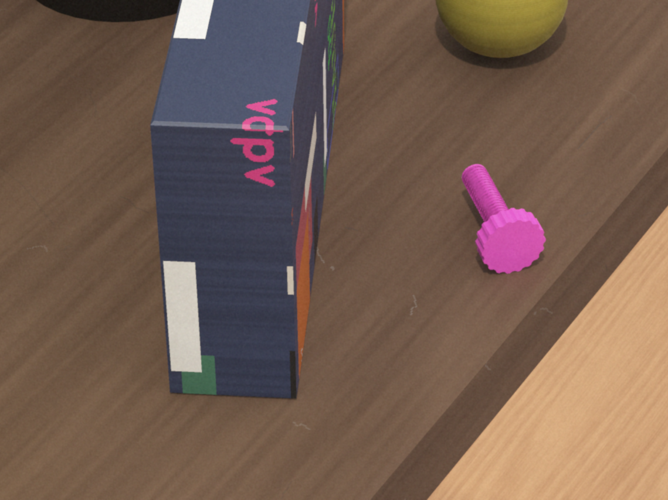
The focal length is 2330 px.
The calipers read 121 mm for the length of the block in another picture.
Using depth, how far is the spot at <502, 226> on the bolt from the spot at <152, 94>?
140 mm
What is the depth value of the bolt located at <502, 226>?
658 mm
